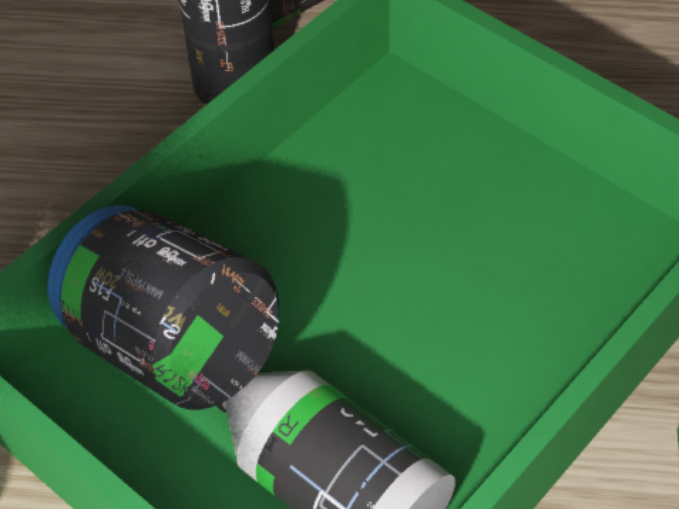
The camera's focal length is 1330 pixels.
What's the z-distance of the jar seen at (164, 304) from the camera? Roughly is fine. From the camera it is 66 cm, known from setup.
66 cm.
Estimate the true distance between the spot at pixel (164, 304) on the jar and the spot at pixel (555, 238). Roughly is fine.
29 cm.
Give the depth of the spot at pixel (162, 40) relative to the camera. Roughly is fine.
96 cm.
